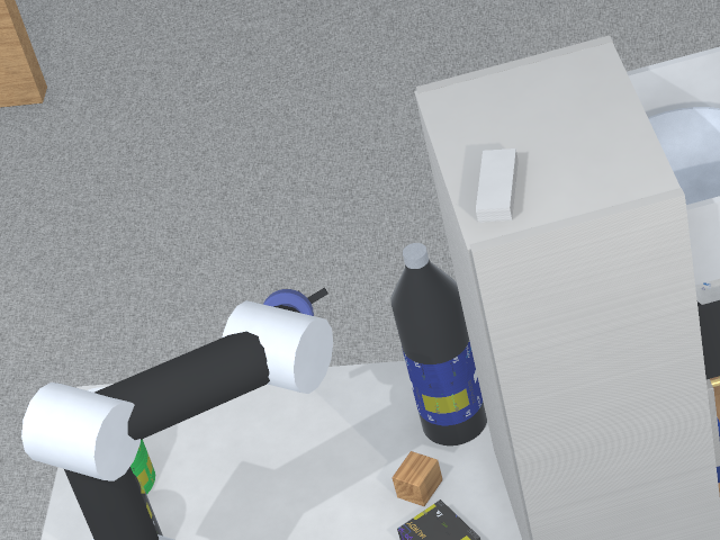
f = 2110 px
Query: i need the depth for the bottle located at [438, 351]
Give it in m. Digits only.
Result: 2.64
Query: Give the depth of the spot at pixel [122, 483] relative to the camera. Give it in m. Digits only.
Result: 2.36
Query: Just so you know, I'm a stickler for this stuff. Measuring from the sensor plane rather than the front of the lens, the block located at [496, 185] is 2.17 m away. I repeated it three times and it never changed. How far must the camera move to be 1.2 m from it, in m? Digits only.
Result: 0.97
